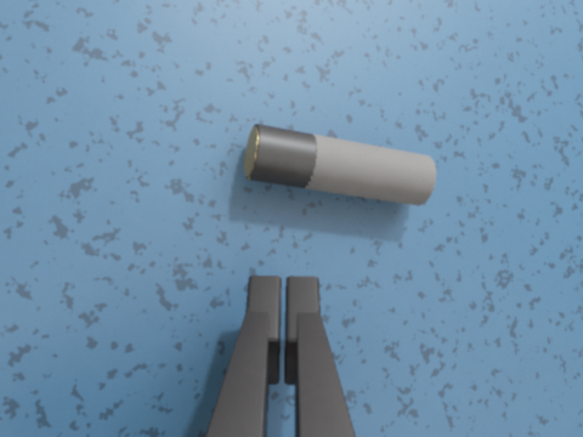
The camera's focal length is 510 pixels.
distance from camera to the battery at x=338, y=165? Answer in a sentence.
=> Measured from the camera, the battery at x=338, y=165 is 12.7 cm away.
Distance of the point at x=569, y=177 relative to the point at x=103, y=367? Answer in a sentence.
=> The straight-line distance between the point at x=103, y=367 and the point at x=569, y=177 is 15.4 cm.
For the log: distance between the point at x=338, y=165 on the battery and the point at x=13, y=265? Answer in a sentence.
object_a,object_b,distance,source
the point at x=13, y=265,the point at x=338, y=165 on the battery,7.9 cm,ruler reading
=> From the point at x=338, y=165 on the battery to the point at x=13, y=265 it is 7.9 cm.
